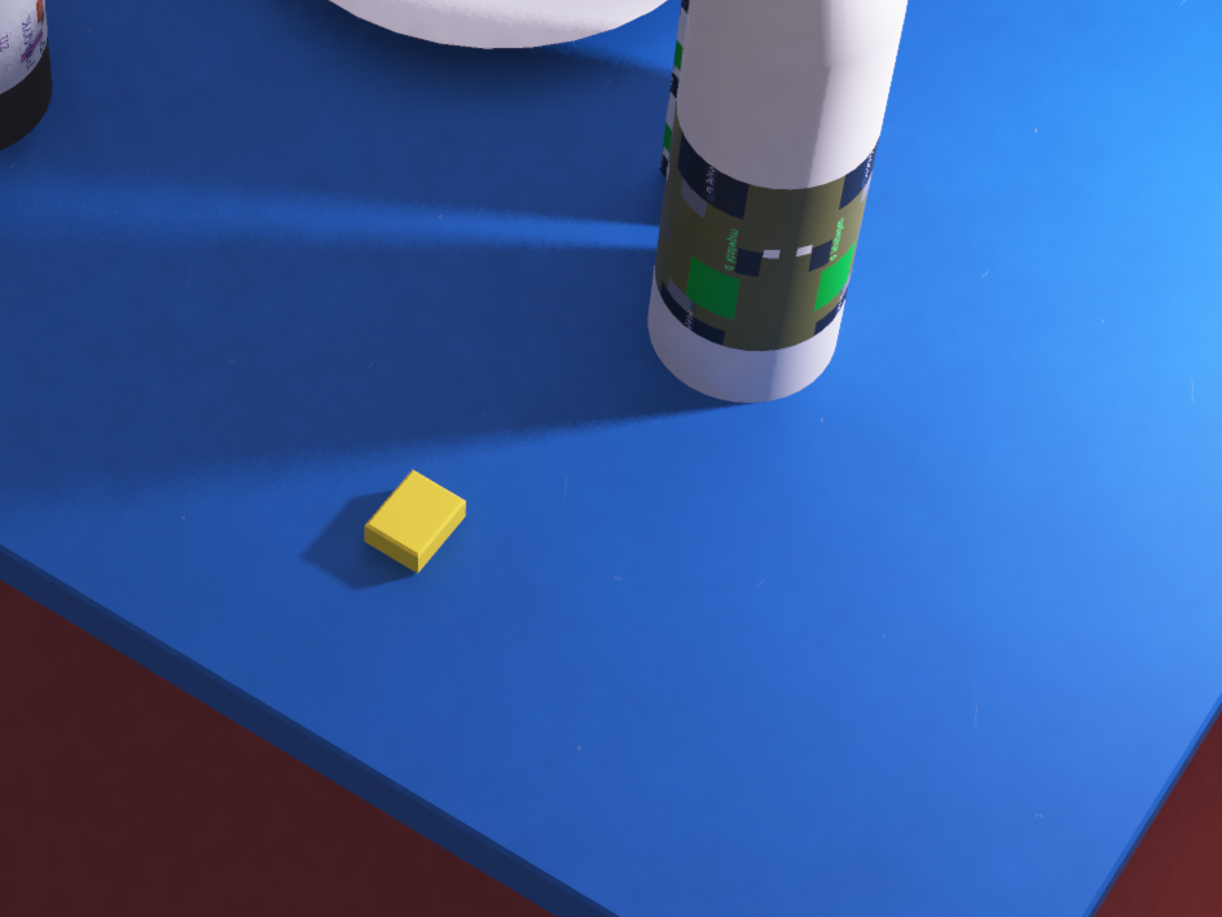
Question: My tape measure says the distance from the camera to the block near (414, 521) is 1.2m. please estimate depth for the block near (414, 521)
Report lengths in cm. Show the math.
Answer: Depth ~ 120.0 cm (given)
There's nothing to calculate: the depth is 120.0 cm.
